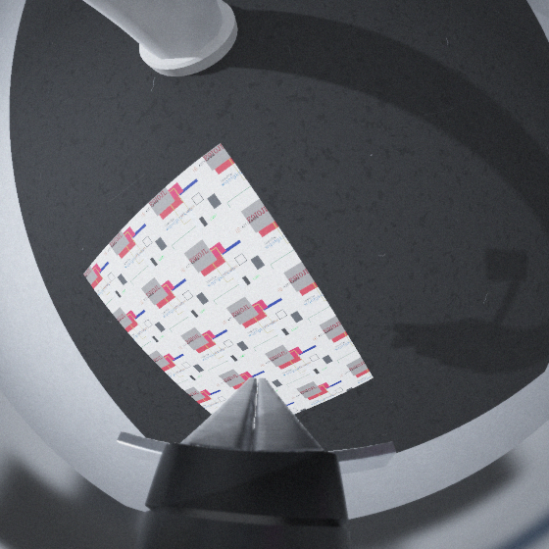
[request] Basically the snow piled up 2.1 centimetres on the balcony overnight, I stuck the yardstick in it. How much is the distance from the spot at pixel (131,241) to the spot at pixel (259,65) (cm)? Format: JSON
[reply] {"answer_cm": 20}
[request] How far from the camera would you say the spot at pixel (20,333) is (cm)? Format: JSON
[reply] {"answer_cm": 117.4}
